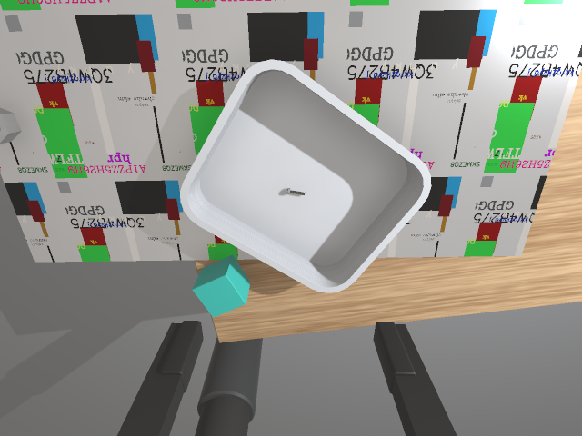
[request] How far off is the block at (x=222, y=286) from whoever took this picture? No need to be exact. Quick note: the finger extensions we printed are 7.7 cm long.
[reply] 37 cm.
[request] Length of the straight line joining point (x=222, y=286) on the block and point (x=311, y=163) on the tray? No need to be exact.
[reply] 17 cm.
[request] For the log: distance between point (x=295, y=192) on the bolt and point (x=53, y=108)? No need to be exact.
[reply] 27 cm.
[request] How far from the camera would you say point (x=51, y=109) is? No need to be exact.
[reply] 33 cm.
